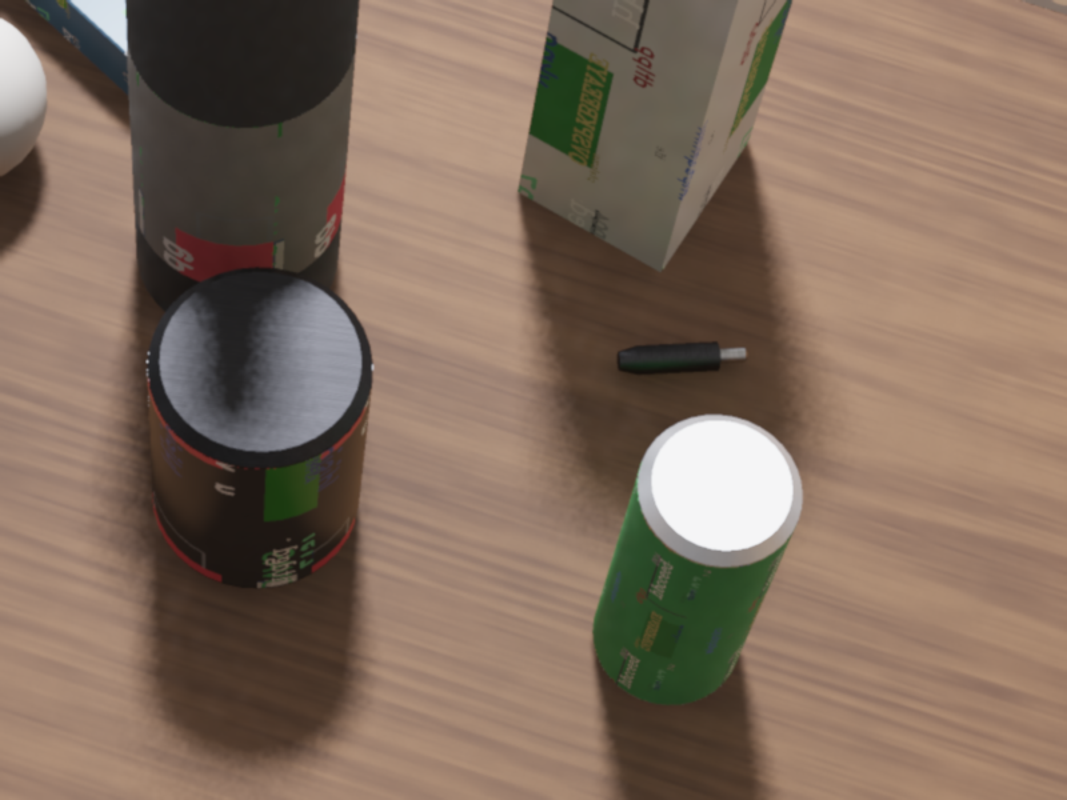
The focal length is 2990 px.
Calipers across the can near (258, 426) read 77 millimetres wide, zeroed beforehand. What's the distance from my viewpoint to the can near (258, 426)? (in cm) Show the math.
Physical size ≈ 7.7 cm (from the question)
Edge pixels: (150, 427), (367, 427)
Size in pixels = 367 - 150 = 217 px
Distance = focal length × physical size / size in pixels = 2990 × 7.7 / 217 = 106.1 cm
